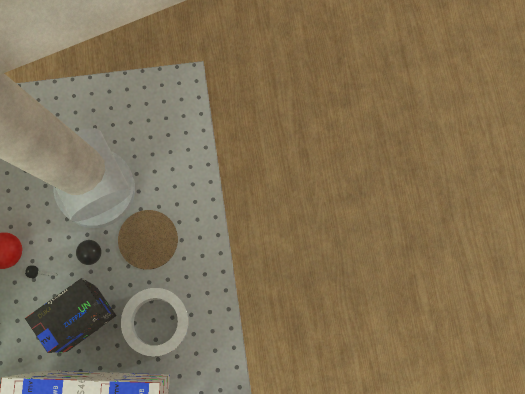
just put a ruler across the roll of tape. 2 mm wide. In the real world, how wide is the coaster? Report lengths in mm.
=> 102 mm
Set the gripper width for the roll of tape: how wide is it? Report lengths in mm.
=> Roughly 109 mm. The 2 mm figure must have the wrong number or unit.
